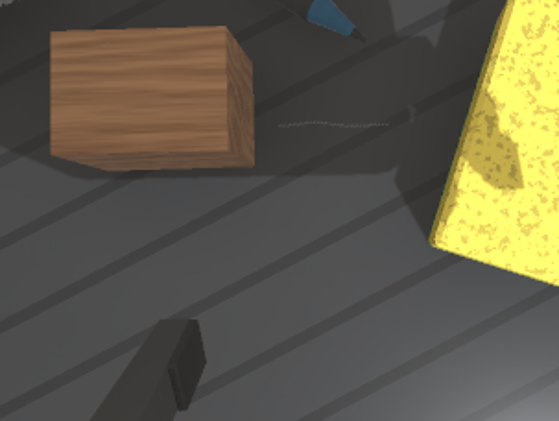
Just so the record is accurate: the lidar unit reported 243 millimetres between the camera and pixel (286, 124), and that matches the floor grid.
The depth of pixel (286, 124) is 243 millimetres.
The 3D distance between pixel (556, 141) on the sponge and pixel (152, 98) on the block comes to 149 millimetres.
